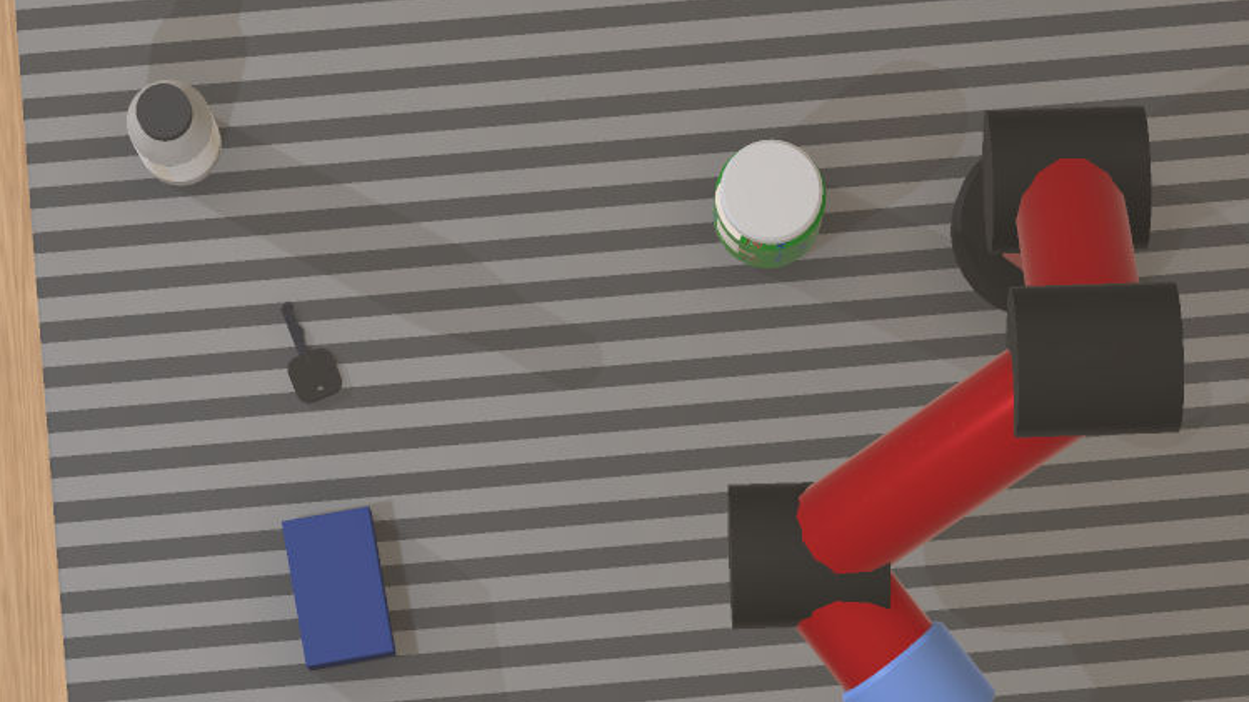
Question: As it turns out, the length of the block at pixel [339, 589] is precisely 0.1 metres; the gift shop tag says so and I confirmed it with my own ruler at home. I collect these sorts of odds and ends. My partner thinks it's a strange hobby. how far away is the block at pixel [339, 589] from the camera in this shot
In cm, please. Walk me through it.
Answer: Actual size = 10.0 cm (given)
Edge pixels: (325, 513), (351, 663)
Size in the image = √((351 - 325)² + (663 - 513)²) = 152 px
Focal length ≈ 5500 px
Depth = focal length × actual size / size in the image = 5500 × 10.0 / 152 = 361.8 cm
